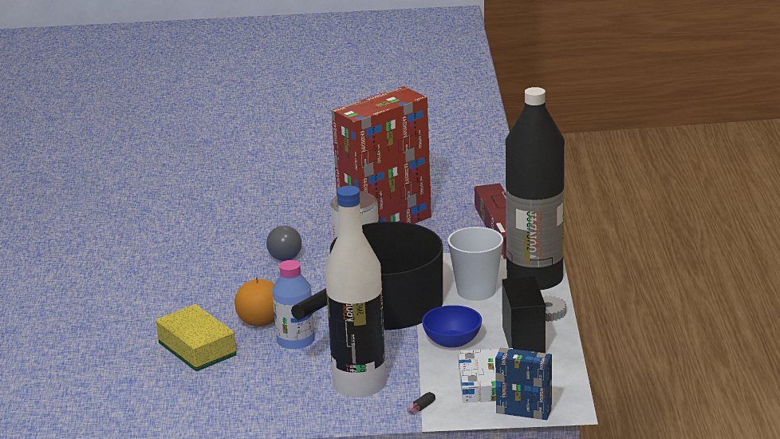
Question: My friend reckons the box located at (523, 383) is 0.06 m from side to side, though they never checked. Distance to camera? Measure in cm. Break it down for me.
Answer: Physical span ~ 7.5 cm
Endpoints: (496, 383), (551, 383)
Span in pixels = 551 - 496 = 55 px
Focal length ~ 1720 px
Distance from the camera = focal length * physical span / span in pixels = 1720 * 7.5 / 55 = 234.5 cm
